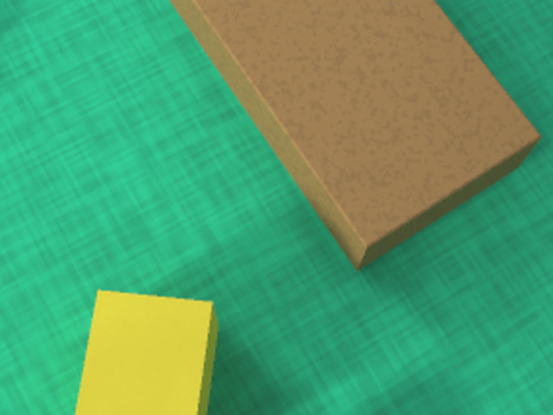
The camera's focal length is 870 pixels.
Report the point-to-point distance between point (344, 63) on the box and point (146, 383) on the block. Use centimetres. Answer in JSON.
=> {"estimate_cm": 13.7}
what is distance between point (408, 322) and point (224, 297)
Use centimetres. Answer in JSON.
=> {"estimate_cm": 7.1}
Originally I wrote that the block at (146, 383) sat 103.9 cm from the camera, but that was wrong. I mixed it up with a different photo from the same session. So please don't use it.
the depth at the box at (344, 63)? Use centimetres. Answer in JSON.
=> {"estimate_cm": 32.7}
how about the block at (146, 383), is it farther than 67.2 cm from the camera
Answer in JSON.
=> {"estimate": false}
